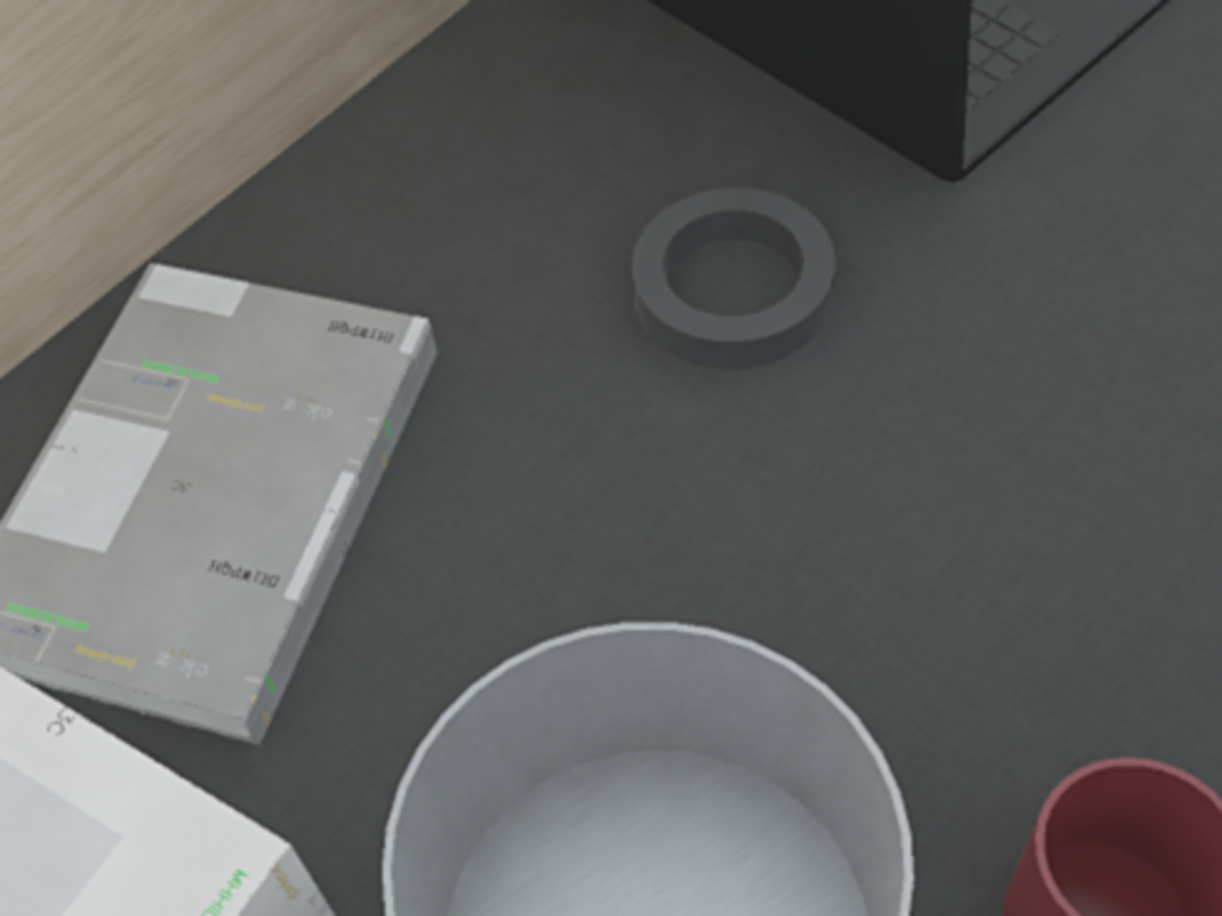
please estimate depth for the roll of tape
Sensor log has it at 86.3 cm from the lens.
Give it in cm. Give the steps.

Distance ≈ 86.3 cm (your figure)
Answer: 86.3 cm
